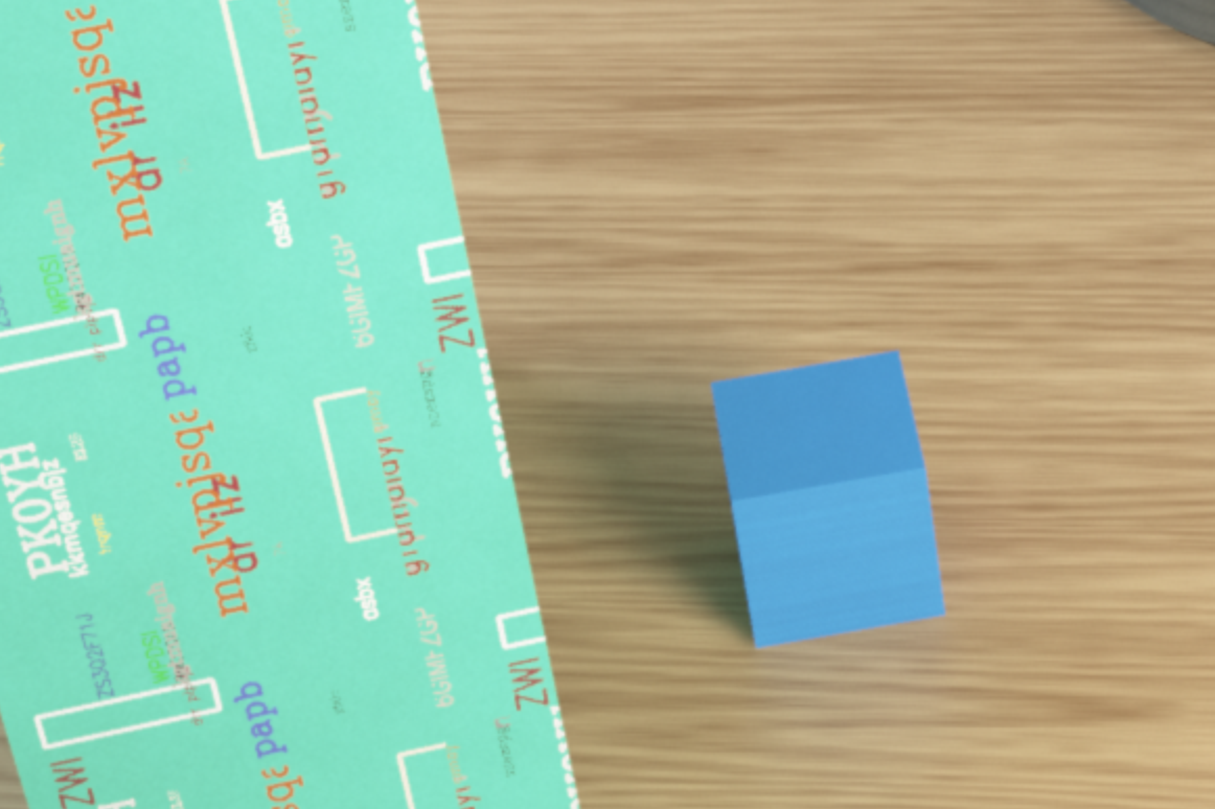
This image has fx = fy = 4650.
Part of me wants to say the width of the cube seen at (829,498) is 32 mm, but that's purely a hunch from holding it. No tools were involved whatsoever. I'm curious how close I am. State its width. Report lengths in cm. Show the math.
Distance from the camera: about 64.1 cm
Edge pixels: (735, 515), (924, 482)
Size in pixels = sqrt((924 - 735)^2 + (515 - 482)^2) = 192 px
True size = distance from the camera * size in pixels / focal length = 64.1 * 192 / 4650 = 2.6 cm
